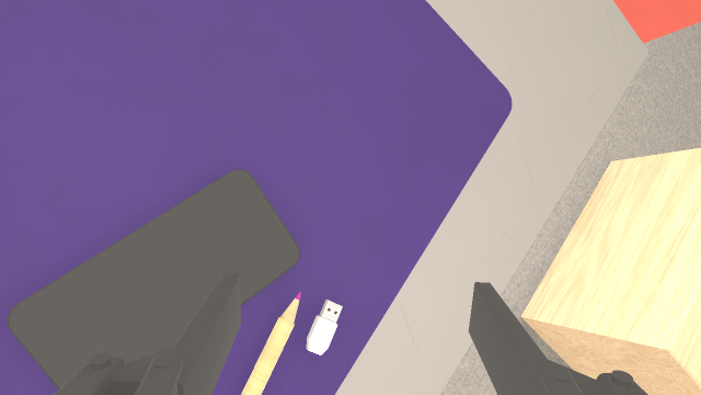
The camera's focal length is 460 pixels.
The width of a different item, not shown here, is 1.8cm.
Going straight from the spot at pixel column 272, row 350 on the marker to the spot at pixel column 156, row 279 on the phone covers 8.3cm.
